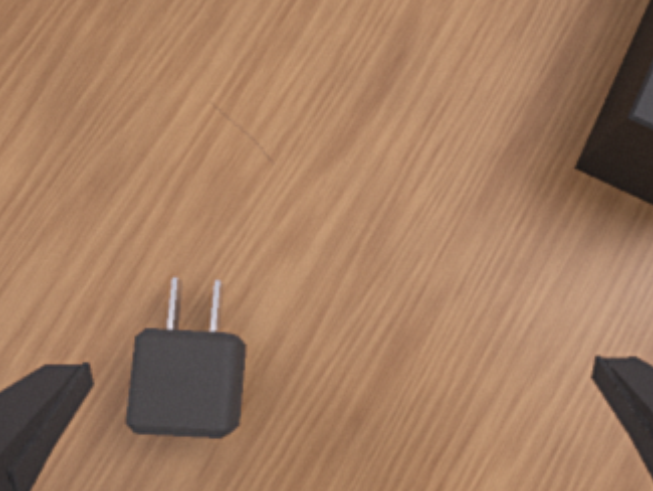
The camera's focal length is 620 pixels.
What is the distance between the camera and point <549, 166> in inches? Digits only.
8.1
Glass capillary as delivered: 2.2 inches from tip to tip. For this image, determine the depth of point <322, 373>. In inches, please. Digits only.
7.6
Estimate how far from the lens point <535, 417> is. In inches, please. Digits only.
7.4
